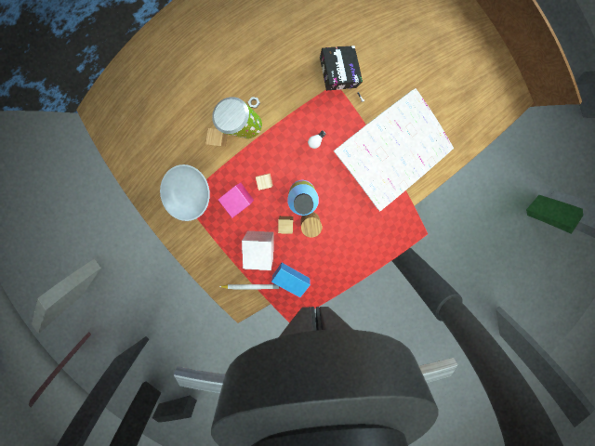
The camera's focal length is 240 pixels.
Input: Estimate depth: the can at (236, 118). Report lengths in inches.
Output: Somewhere near 11.6 inches.
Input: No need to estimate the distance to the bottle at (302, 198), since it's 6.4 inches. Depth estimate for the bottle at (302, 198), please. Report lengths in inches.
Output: The depth is 6.4 inches.
